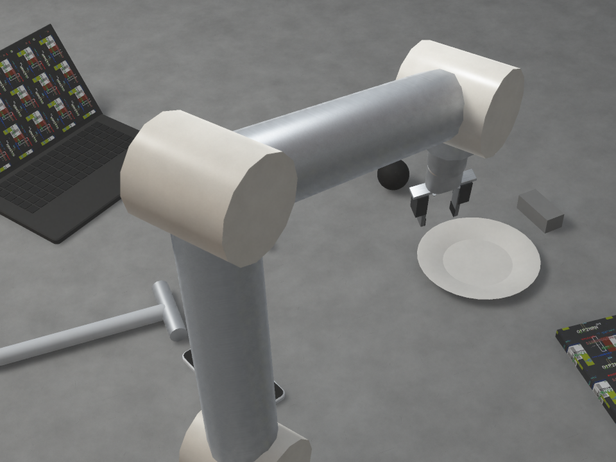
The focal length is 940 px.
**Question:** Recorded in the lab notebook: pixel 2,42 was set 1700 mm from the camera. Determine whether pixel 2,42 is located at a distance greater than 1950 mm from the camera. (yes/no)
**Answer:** No.

